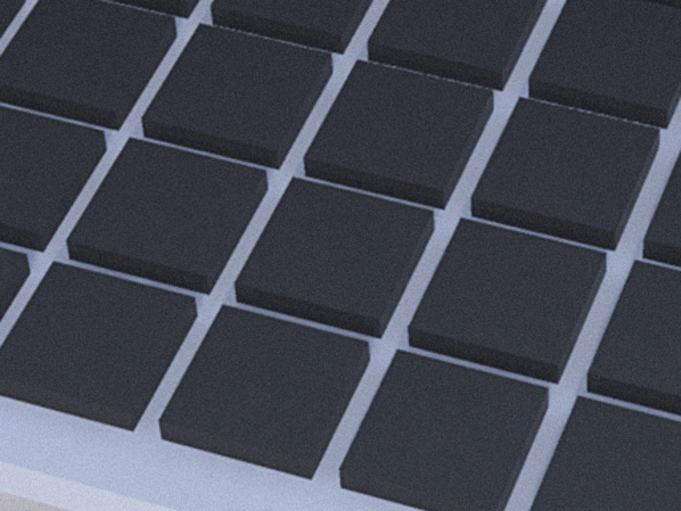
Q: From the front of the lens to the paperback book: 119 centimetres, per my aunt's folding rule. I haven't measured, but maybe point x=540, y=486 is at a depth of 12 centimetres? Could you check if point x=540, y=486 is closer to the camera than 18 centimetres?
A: no
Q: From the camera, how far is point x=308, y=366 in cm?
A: ~28 centimetres
